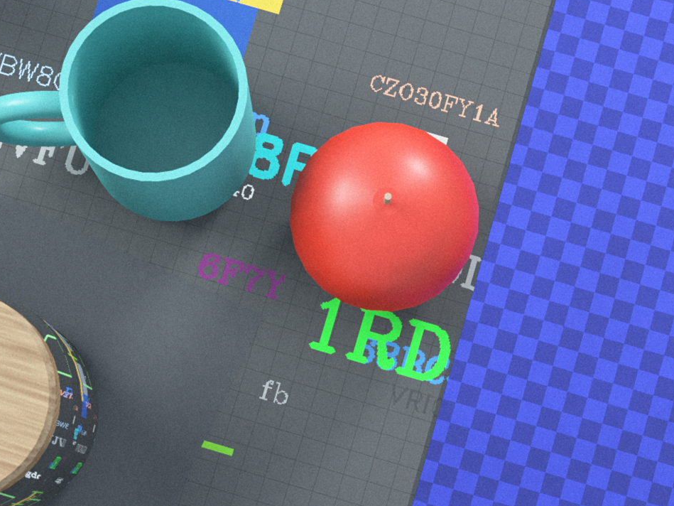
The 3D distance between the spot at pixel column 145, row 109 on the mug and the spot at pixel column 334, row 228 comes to 11.1 centimetres.
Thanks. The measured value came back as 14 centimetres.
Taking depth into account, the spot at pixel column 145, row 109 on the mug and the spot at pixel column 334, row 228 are 14 centimetres apart.
